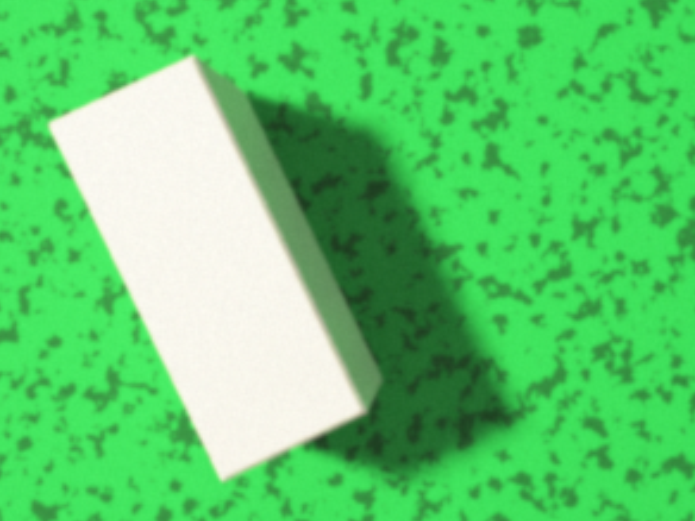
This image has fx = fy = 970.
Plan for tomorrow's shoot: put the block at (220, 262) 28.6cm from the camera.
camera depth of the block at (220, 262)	18.6cm
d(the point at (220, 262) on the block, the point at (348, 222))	4.9cm
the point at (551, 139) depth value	22.2cm
